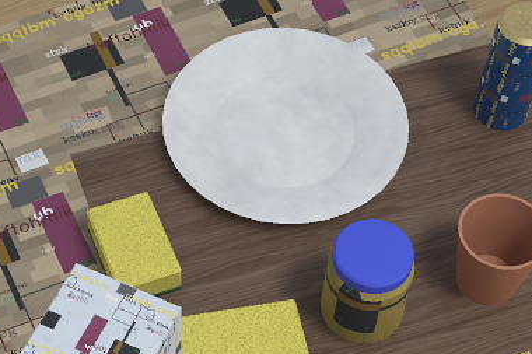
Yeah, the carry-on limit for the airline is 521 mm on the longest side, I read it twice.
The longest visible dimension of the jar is 113 mm.
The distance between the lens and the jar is 1179 mm.
